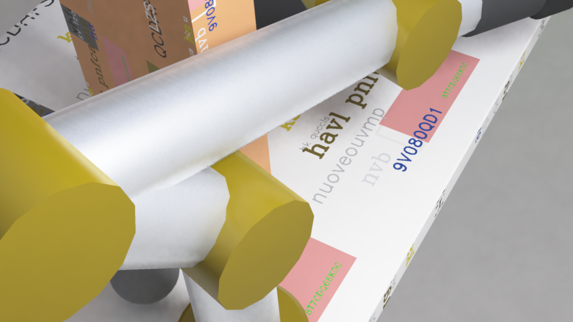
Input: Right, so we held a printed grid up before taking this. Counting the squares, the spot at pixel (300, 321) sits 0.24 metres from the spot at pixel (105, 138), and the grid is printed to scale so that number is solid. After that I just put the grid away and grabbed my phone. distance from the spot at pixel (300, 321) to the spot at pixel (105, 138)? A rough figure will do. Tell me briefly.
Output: 0.24 metres
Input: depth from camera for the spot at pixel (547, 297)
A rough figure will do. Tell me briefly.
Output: That's 1.27 metres.
